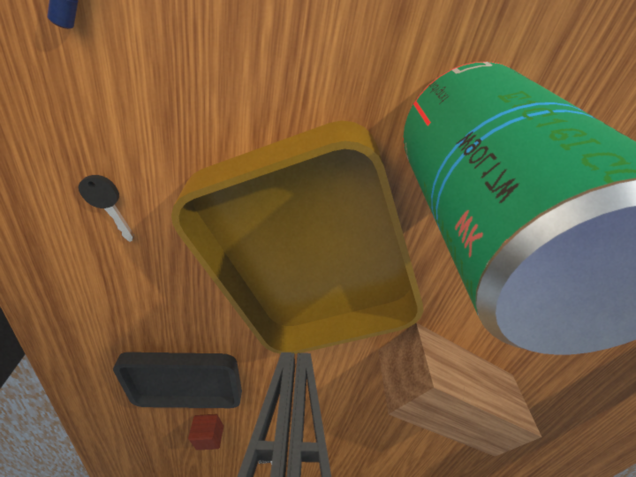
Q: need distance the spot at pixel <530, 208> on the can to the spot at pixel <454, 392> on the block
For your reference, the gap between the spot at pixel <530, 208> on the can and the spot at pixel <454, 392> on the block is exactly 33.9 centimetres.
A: 33.9 centimetres
